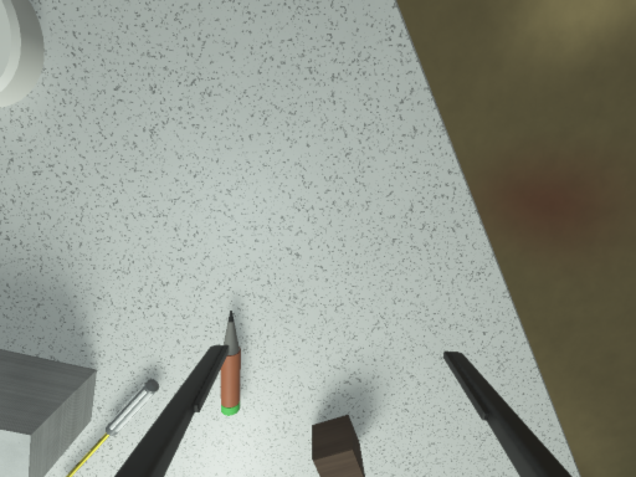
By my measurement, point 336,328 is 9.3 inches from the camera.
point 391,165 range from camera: 8.1 inches
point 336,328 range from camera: 9.3 inches
